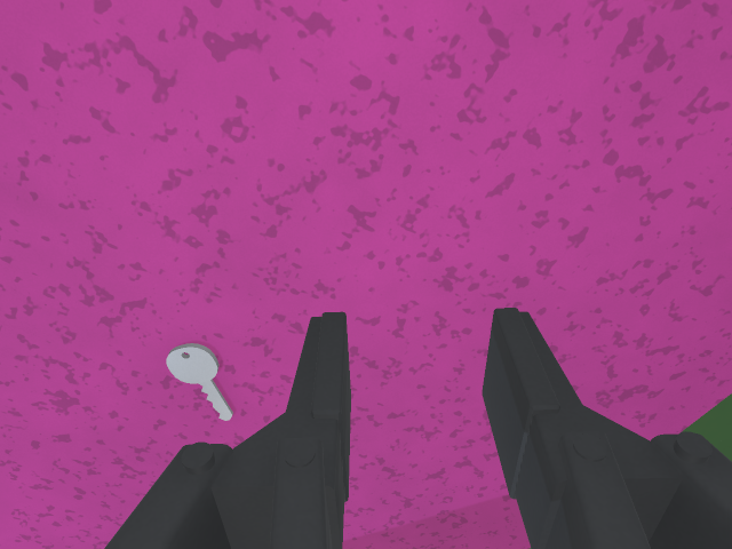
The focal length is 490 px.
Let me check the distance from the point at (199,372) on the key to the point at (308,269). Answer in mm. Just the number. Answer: 82
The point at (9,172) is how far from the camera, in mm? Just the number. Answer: 192
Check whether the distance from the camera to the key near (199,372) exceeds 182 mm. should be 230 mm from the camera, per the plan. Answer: yes
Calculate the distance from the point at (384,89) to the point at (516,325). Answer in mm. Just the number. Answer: 115
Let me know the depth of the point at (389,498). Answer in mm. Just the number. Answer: 315
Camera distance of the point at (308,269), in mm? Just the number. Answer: 220
